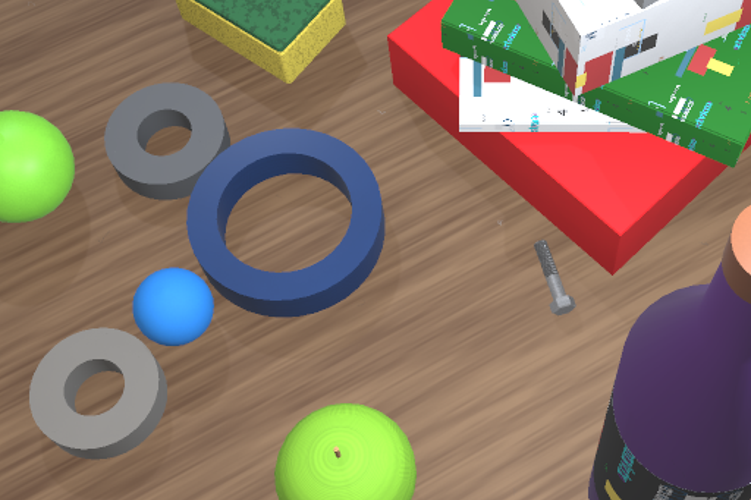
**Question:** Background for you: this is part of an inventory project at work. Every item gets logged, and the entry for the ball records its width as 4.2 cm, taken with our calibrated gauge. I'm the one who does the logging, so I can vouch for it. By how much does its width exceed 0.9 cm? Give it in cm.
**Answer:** 3.3

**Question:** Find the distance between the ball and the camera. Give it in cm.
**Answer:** 64.9

